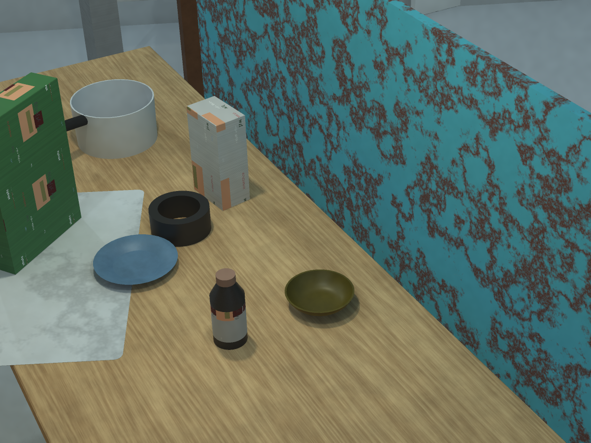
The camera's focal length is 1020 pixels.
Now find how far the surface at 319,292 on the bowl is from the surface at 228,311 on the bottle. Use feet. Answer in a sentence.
Going straight from the surface at 228,311 on the bottle to the surface at 319,292 on the bowl covers 0.7 ft.

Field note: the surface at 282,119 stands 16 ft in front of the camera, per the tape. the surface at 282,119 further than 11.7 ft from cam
yes

